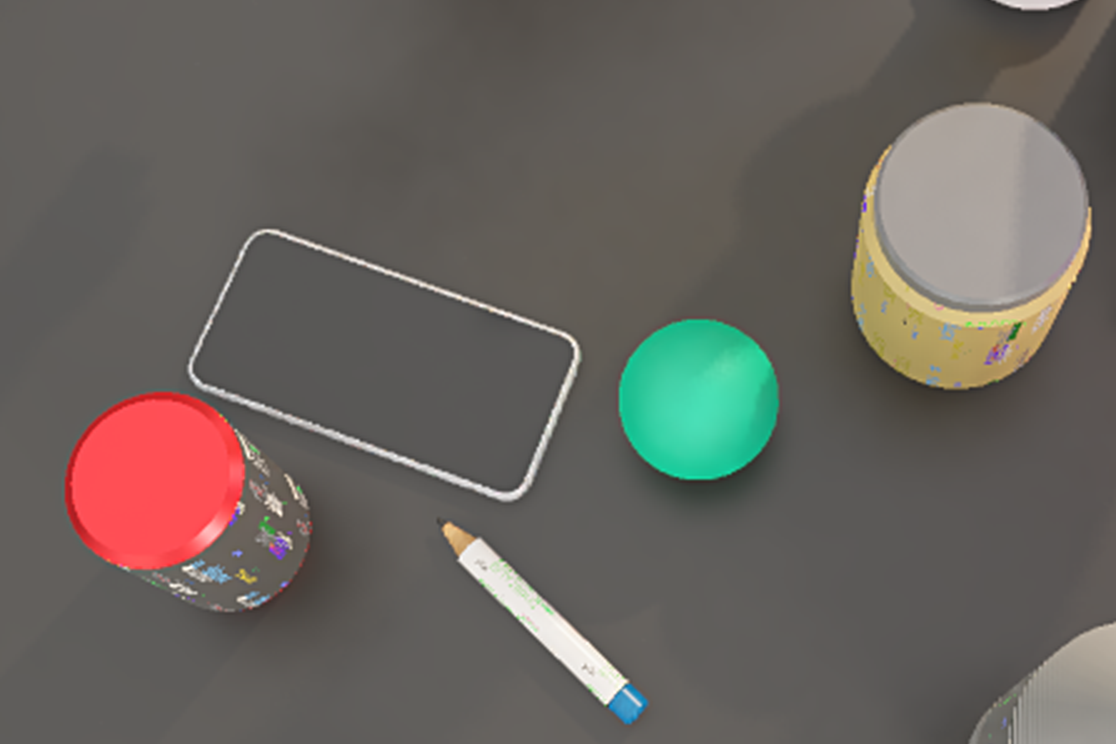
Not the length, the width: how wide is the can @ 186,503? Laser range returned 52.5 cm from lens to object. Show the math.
Distance = 52.5 cm (given)
Opposite edges: (148, 581), (230, 424)
Size in the image = √((230 - 148)² + (581 - 424)²) = 177 px
Focal length ≈ 1960 px
Real size = distance × size in the image / focal length = 52.5 × 177 / 1960 = 4.7 cm
